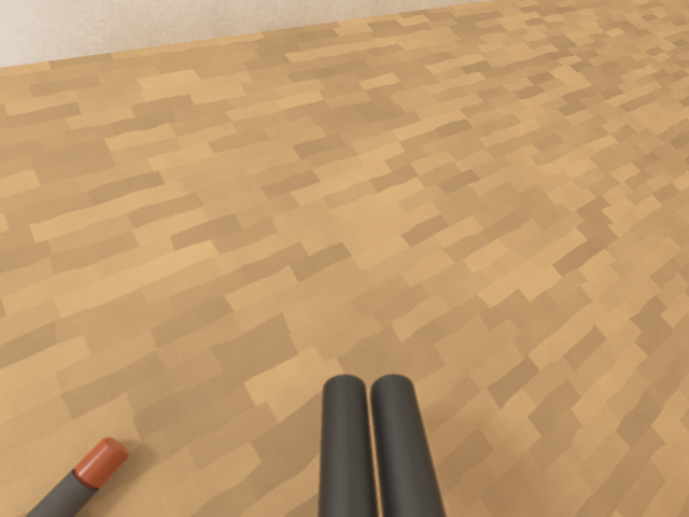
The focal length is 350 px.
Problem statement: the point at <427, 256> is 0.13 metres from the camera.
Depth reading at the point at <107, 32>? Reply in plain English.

0.339 metres from the camera.

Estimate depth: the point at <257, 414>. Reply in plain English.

0.094 metres from the camera.

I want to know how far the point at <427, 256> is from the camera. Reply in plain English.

From what you told me, 0.13 metres.

